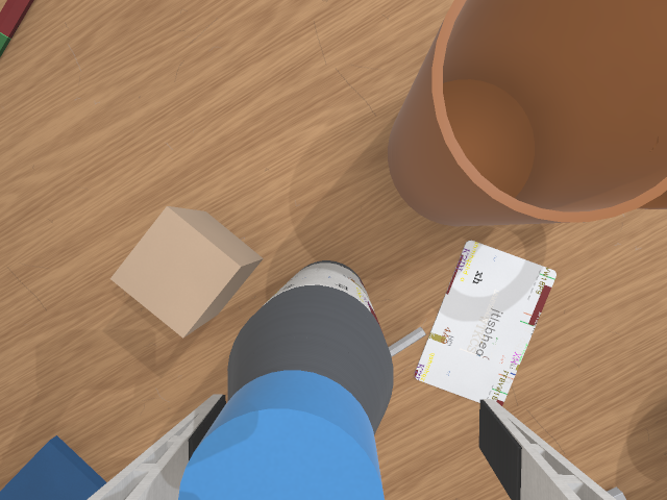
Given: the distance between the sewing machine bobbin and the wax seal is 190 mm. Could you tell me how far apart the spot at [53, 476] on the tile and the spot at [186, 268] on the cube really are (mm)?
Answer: 167 mm
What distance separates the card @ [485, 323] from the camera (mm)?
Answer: 189 mm
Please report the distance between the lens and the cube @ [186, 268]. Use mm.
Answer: 149 mm
